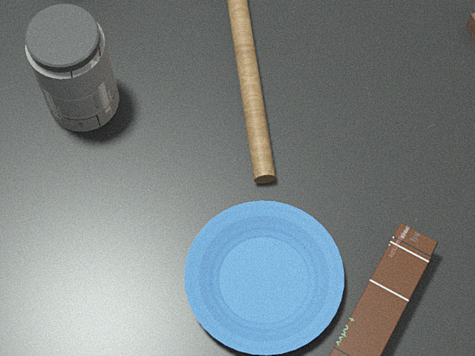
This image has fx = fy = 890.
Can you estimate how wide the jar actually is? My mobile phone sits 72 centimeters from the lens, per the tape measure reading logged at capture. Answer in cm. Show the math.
Depth ~ 94.4 cm
Opposite edges: (37, 82), (108, 52)
Size in pixels = sqrt((108 - 37)**2 + (82 - 52)**2) = 77 px
Real size = depth * size in pixels / focal length = 94.4 * 77 / 890 = 8.2 cm
